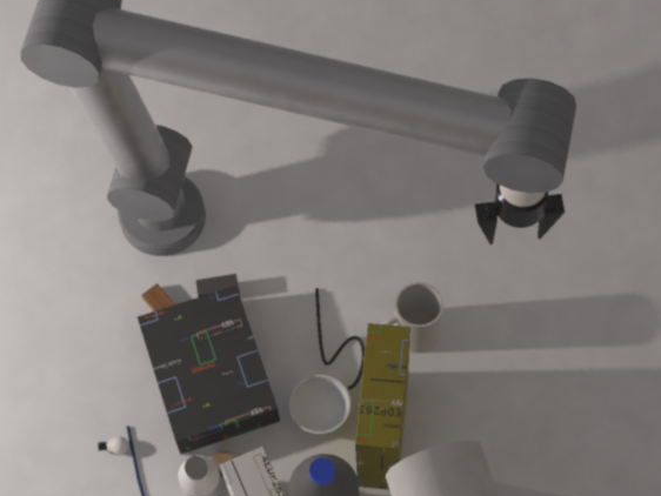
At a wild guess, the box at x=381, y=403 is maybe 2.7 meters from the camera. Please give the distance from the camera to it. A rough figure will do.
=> 2.1 meters
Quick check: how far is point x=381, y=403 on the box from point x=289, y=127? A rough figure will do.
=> 0.6 meters
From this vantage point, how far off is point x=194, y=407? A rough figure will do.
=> 2.3 meters
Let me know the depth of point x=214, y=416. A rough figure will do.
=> 2.3 meters
